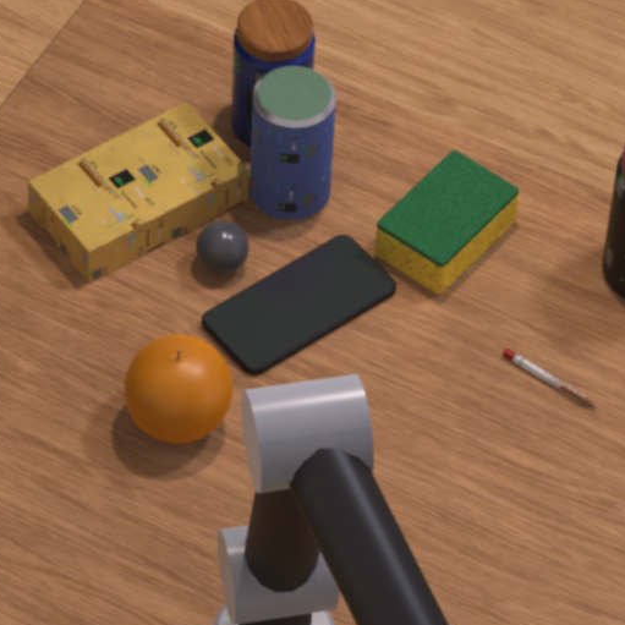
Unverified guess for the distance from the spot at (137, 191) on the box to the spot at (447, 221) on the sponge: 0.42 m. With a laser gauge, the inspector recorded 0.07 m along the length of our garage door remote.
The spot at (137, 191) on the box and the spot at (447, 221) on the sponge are 0.25 m apart.
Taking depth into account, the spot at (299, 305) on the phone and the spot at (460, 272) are 0.14 m apart.
